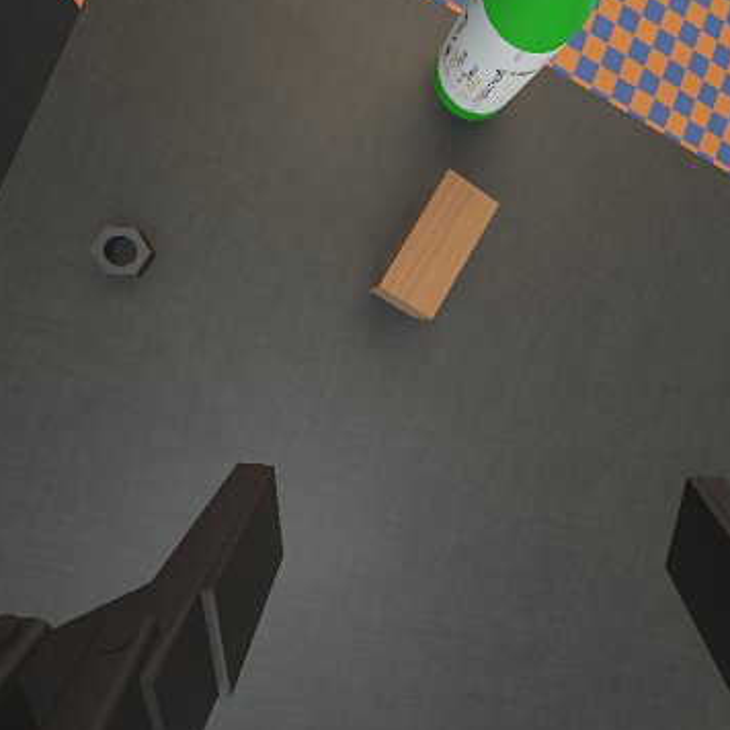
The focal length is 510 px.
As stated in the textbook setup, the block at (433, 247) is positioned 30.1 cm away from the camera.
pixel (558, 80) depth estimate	34.8 cm
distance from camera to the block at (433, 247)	30.1 cm
